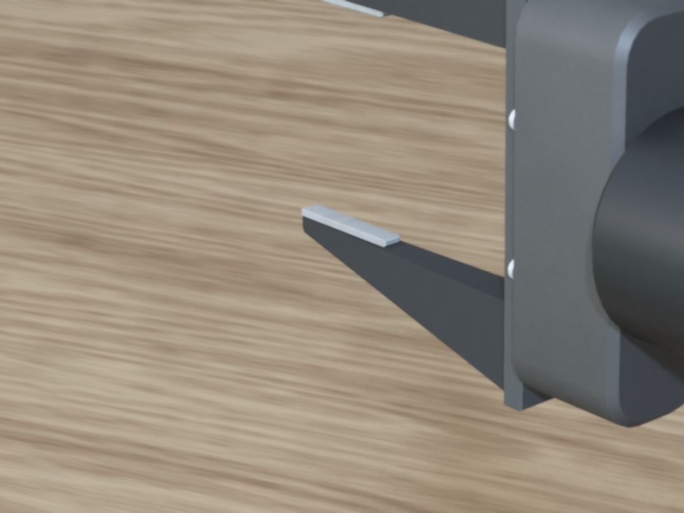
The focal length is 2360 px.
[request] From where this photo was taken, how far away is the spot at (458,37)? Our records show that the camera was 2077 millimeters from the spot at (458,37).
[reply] 2077 millimeters
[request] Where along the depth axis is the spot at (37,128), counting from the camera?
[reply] About 2054 millimeters
